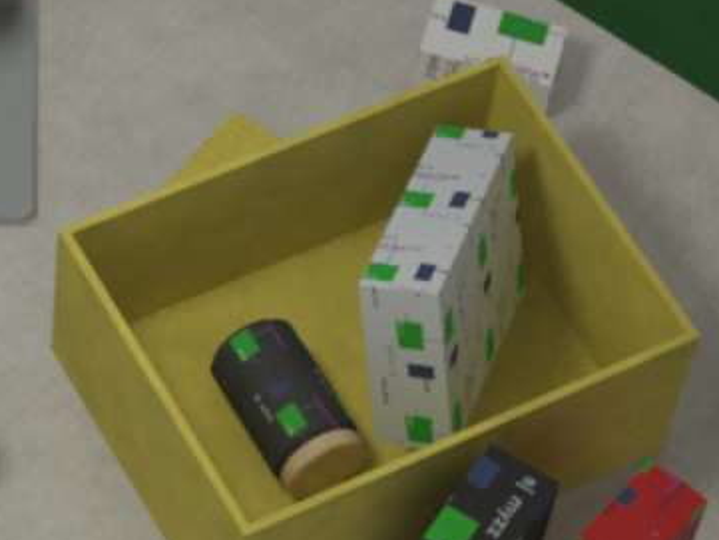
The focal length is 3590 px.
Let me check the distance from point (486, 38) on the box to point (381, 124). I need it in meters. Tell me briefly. roughly 0.2 metres
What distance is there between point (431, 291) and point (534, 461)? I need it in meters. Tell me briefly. Just about 0.2 metres.
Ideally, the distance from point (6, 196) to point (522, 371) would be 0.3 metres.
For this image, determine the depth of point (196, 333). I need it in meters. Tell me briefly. Somewhere near 2.9 metres.
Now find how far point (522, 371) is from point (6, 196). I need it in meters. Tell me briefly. roughly 0.4 metres
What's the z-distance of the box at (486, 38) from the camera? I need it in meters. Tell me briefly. 3.1 metres, roughly.
